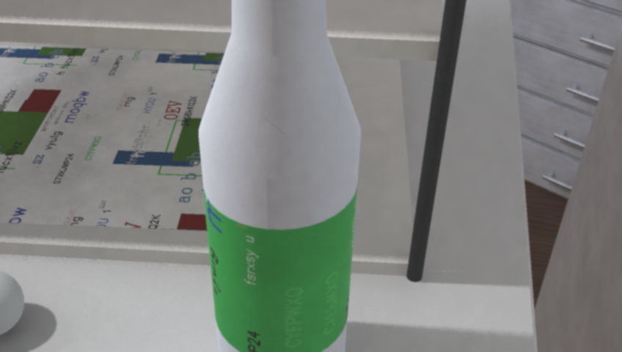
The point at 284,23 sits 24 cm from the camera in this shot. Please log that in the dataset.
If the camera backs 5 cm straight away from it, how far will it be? 29 cm
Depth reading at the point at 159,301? 40.7 cm
